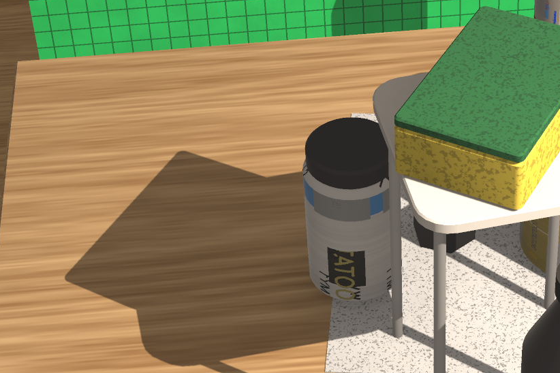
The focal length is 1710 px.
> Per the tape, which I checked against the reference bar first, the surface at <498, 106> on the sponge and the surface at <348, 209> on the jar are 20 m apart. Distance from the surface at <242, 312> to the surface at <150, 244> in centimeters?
Roughly 9.6 centimetres.
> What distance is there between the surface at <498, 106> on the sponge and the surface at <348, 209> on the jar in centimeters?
It looks closer to 19.6 centimetres, so I'd double-check that 20 m.
